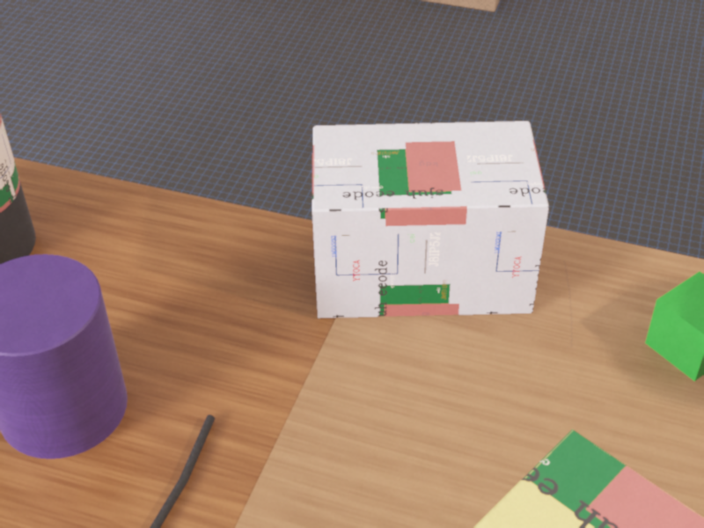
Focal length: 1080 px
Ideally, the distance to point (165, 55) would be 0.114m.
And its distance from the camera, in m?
It's roughly 2.212m from the lens.

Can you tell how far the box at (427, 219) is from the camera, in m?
Looks like 0.514m.

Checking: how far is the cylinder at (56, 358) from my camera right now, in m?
It's 0.457m away.

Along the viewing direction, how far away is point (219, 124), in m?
2.042m.

